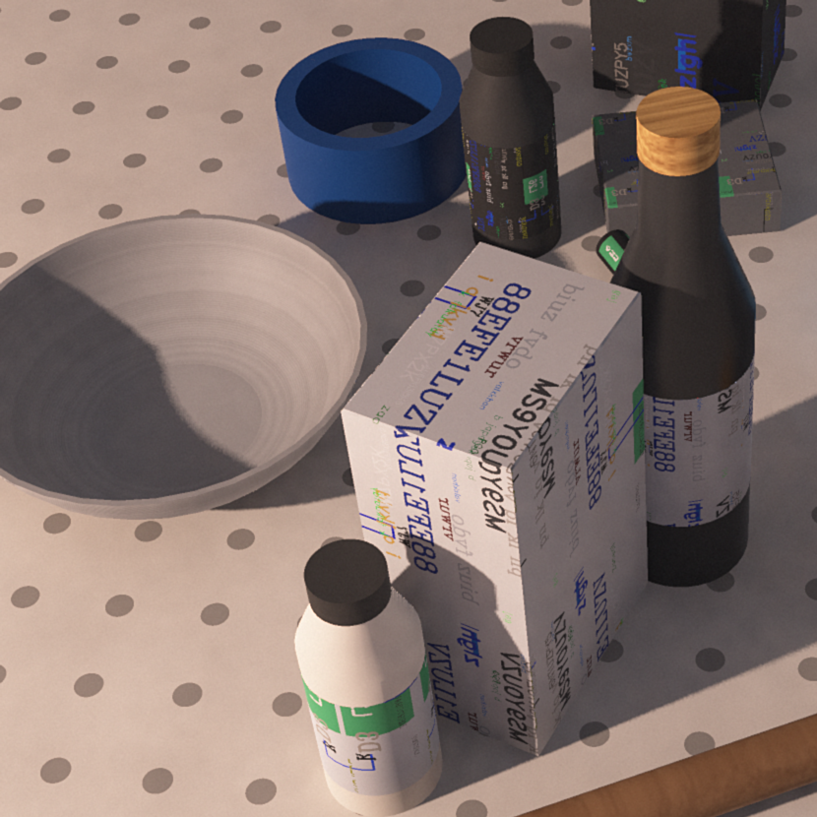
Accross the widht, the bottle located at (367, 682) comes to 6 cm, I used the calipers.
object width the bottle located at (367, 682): 6 cm.
